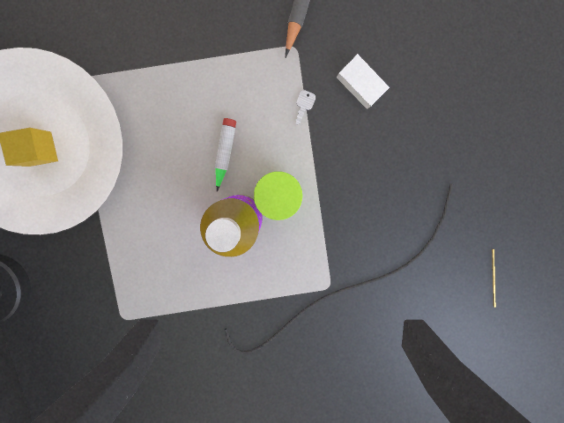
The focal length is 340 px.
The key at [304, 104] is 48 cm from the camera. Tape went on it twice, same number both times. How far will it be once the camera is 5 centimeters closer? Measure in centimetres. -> 43 centimeters
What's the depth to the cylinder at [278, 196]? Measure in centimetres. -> 42.1 centimeters
